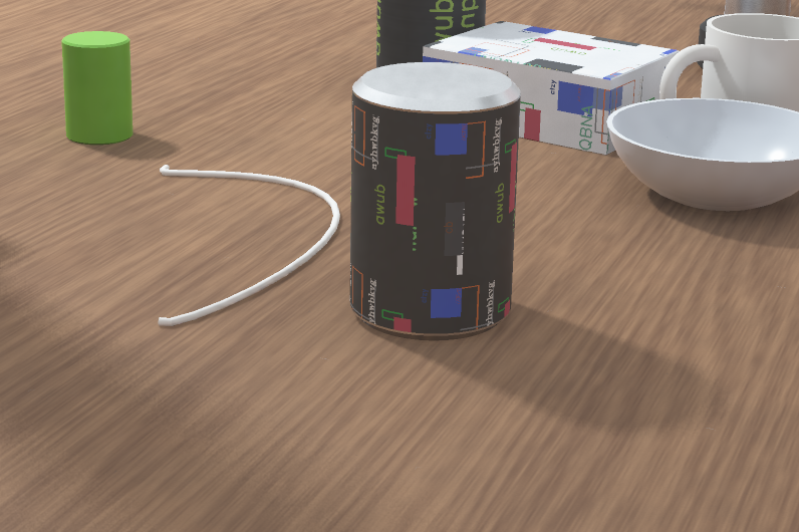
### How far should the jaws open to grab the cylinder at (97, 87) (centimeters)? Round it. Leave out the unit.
4

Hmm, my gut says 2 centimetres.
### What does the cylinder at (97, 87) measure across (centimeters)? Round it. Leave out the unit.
4

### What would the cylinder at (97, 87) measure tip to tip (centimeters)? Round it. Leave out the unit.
7

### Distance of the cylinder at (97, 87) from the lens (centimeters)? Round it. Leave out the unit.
98

